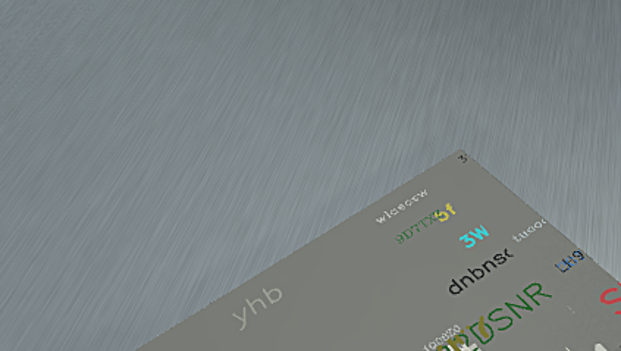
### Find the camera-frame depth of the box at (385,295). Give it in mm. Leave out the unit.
249

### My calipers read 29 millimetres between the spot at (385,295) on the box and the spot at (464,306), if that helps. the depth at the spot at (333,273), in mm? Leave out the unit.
265

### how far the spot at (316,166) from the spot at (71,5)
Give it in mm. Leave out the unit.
276

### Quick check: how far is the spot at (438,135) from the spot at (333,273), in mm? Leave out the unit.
104

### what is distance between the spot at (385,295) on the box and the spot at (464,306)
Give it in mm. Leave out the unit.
29

